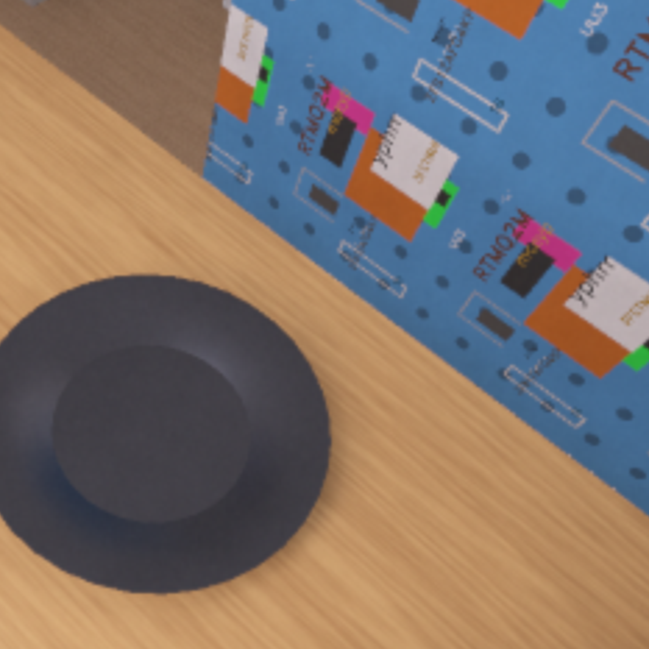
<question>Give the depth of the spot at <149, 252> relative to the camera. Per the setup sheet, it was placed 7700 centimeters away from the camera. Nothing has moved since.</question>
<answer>About 48.2 centimeters, going by the photo. Is 7700 centimeters a typo?</answer>
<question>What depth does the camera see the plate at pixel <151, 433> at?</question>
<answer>It's about 40.6 centimeters away.</answer>
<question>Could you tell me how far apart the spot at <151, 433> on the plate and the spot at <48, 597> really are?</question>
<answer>I'd say 10.6 centimeters.</answer>
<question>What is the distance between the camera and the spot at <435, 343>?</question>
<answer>101.7 centimeters or so.</answer>
